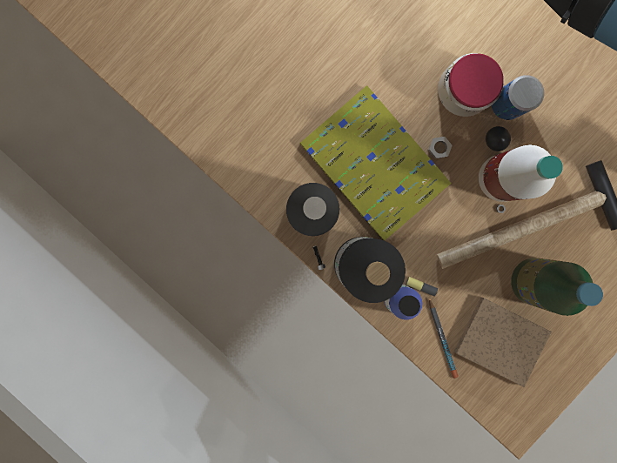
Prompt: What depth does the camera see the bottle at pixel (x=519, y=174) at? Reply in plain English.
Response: 4.5 feet or so.

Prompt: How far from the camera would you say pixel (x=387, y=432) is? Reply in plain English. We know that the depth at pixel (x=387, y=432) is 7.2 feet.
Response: 7.2 feet, going by the figure you gave.

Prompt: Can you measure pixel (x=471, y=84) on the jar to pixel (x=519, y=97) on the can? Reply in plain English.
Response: 0.2 feet

